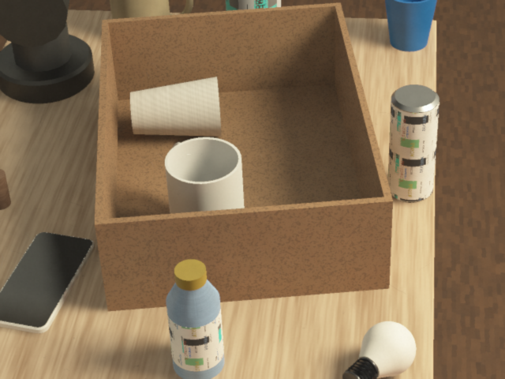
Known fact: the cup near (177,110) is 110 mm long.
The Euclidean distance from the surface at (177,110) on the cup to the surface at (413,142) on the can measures 306 mm.
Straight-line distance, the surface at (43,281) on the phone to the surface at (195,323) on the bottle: 243 mm.
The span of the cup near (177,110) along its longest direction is 110 mm.
